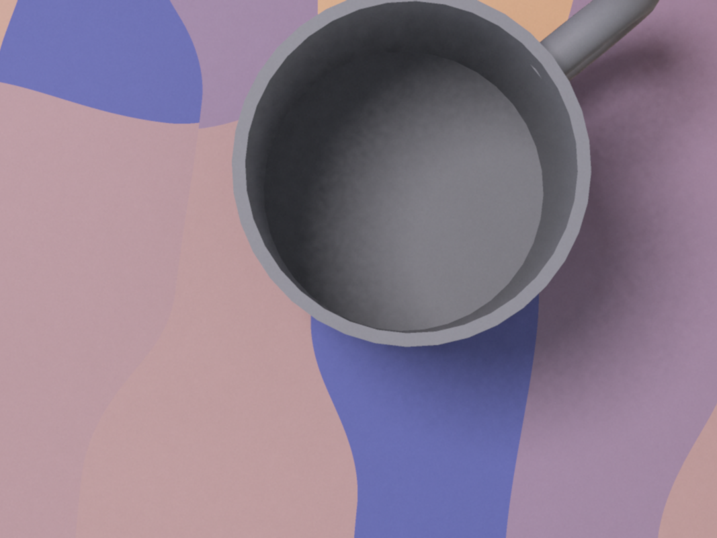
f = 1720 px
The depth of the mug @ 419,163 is 458 mm.
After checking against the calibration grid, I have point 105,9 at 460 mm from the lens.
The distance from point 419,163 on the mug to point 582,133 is 80 mm.
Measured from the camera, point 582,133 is 382 mm away.
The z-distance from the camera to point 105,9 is 460 mm.
